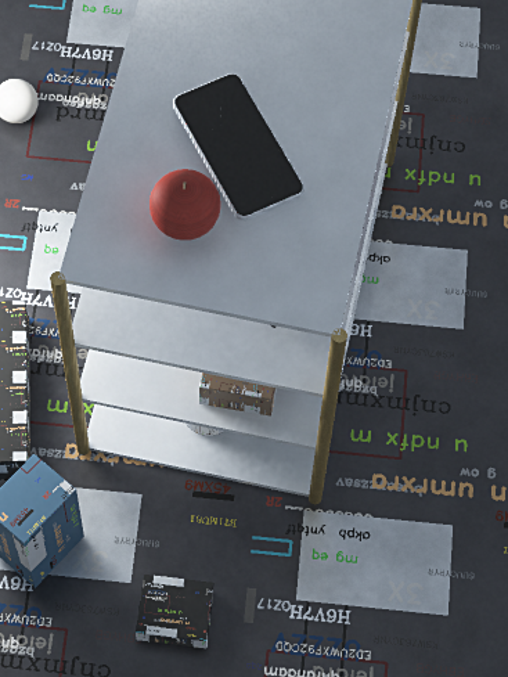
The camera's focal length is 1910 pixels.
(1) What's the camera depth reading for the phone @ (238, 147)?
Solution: Approx. 1.93 metres
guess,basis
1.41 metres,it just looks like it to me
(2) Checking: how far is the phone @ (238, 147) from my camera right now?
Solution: Approx. 1.93 metres
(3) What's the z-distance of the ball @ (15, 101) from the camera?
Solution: Approx. 2.41 metres
